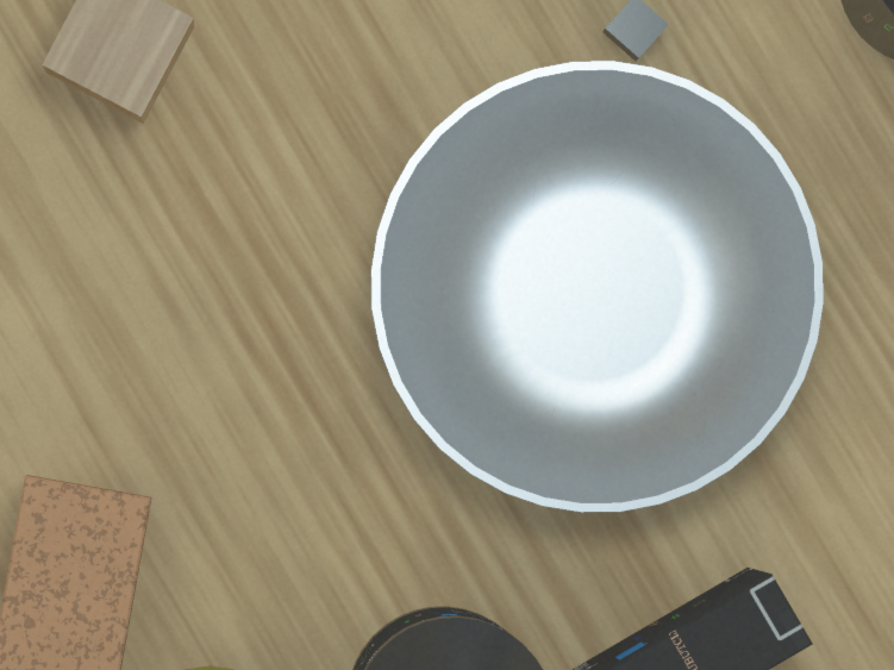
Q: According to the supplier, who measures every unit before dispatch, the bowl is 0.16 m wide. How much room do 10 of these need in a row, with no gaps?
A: 1.6 m.
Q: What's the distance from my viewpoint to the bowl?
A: 1.78 m.
